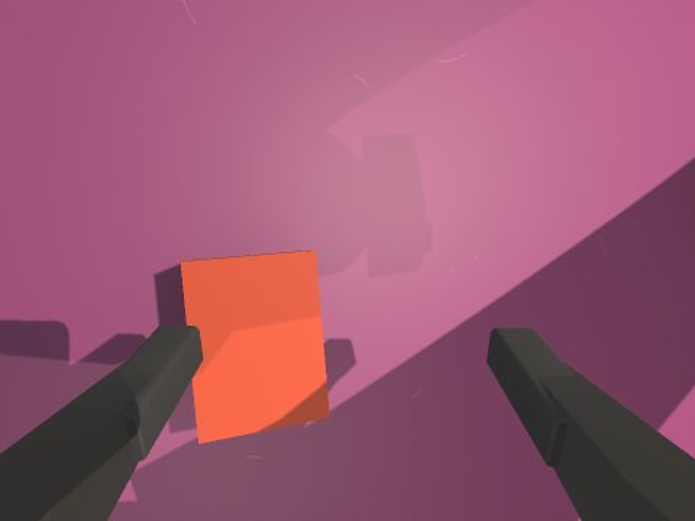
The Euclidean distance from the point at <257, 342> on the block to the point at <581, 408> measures 8.6 cm.
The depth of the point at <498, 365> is 9.4 cm.
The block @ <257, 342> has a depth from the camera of 12.2 cm.
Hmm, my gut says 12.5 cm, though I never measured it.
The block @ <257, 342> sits 12.2 cm from the camera.
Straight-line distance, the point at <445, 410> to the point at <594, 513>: 11 cm.
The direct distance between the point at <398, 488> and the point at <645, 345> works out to 14.1 cm.
